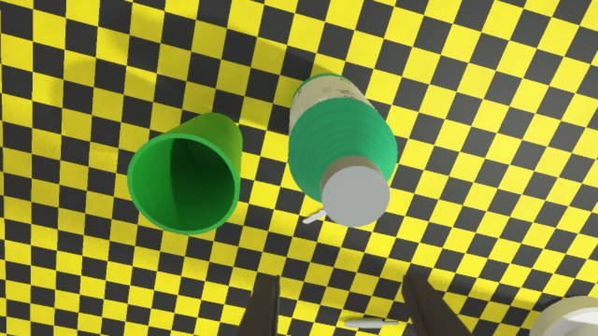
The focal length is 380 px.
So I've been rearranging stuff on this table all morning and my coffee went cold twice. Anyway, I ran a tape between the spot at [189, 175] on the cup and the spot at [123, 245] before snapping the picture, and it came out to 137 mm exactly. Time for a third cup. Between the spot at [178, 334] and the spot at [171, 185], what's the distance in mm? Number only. 238
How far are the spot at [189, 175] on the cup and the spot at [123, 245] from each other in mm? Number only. 137
